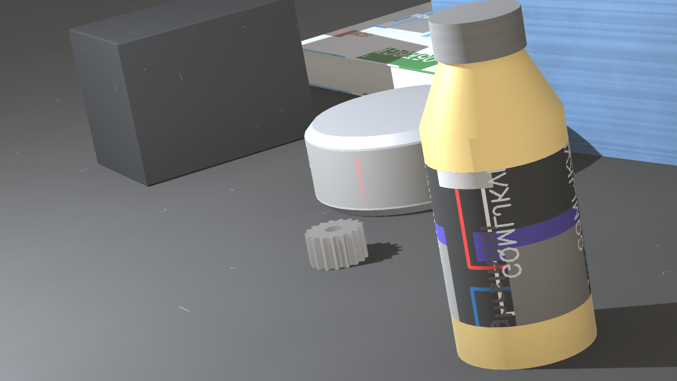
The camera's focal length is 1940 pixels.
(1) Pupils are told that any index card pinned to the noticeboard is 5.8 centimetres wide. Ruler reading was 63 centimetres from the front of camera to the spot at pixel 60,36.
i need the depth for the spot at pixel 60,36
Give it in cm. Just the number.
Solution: 63
